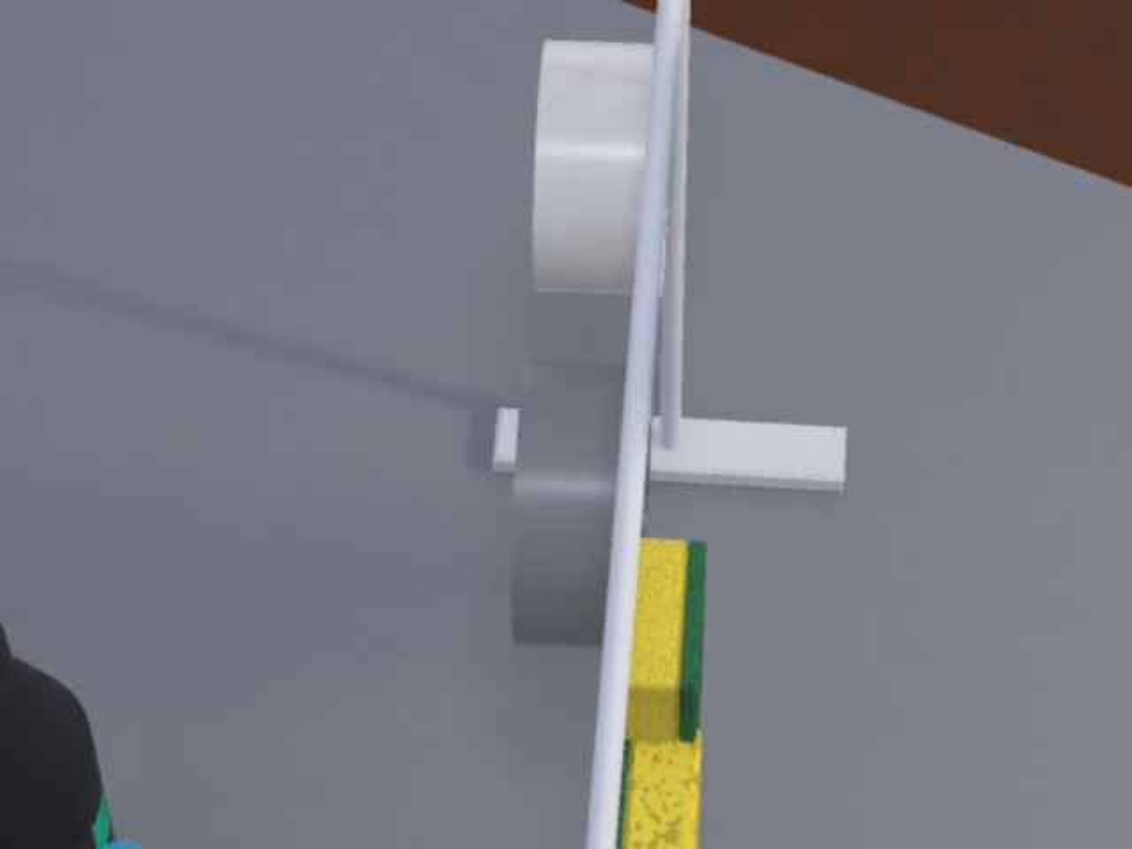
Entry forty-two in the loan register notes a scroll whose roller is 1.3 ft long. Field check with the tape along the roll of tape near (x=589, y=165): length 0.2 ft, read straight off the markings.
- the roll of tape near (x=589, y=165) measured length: 0.2 ft
